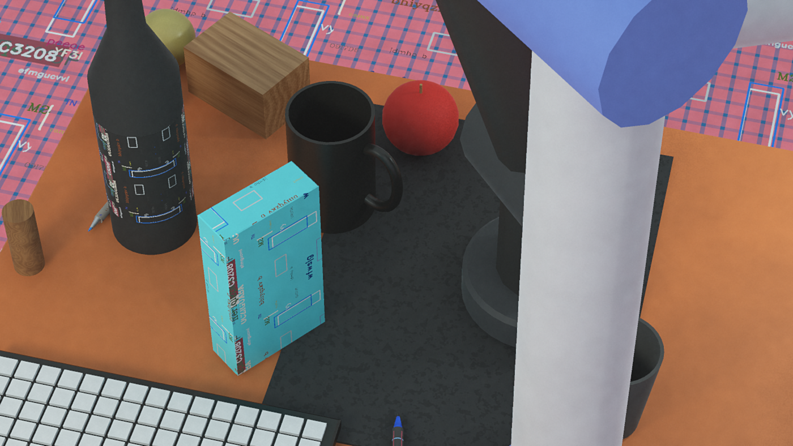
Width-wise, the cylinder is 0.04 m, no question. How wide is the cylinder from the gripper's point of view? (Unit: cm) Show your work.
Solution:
True span = 4.0 cm, as given
There's nothing to calculate: the width is 4.0 cm.
